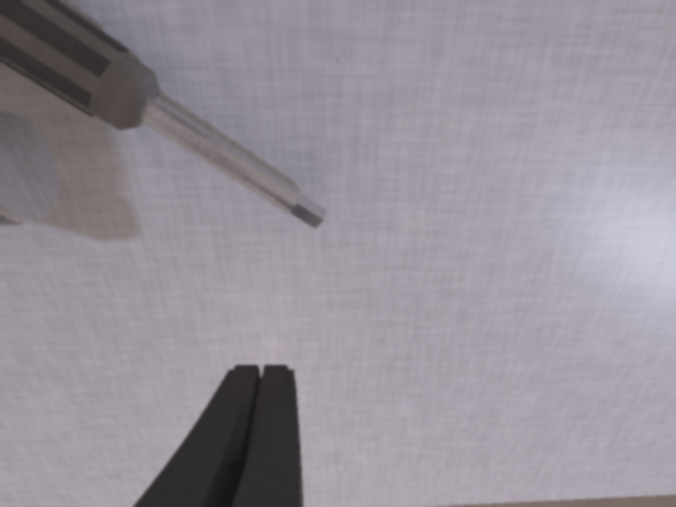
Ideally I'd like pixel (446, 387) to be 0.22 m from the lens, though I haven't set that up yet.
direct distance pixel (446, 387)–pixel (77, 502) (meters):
0.21
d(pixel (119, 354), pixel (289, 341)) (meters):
0.07
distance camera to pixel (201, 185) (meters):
0.13
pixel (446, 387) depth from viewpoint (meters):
0.18
